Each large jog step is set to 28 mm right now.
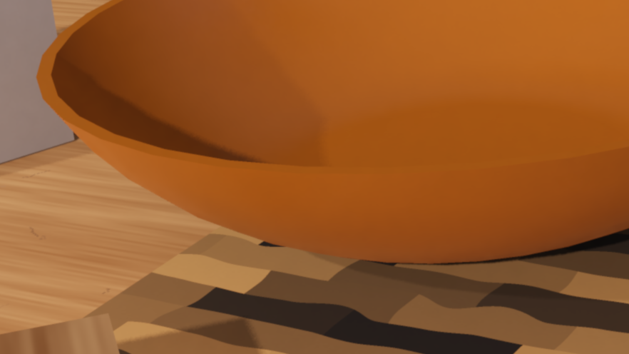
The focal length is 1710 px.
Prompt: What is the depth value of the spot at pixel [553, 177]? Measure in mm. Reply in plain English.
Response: 277 millimetres.

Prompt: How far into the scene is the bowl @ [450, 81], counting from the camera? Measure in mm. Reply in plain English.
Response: The depth is 411 millimetres.

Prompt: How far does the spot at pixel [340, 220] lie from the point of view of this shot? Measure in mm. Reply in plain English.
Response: The depth is 290 millimetres.

